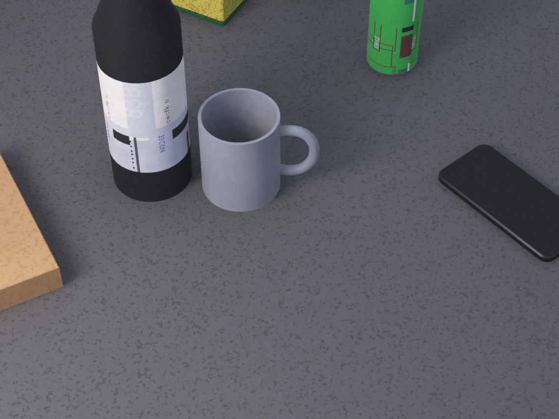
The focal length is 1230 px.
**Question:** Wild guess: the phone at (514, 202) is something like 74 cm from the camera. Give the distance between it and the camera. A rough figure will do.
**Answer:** 115 cm

